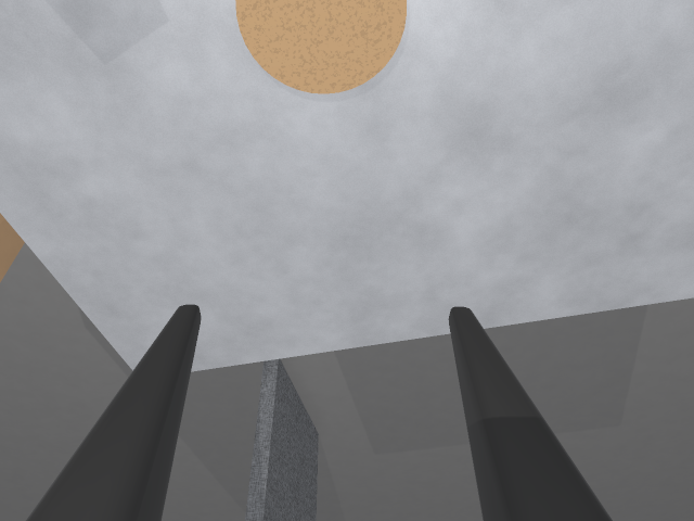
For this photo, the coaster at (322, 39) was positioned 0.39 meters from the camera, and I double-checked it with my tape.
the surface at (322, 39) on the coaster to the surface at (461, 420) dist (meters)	2.765
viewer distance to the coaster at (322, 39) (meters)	0.39
